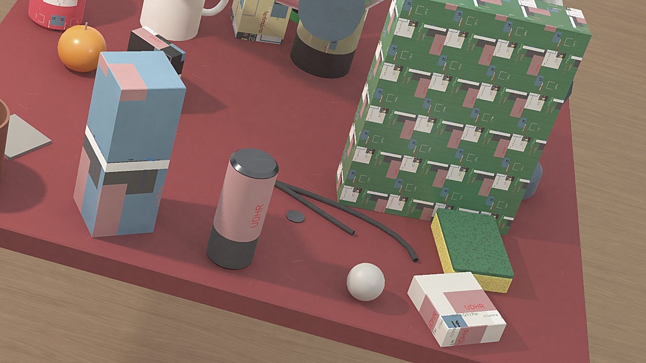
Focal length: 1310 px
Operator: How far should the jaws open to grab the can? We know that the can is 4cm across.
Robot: 4cm.
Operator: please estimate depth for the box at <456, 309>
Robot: 111cm.
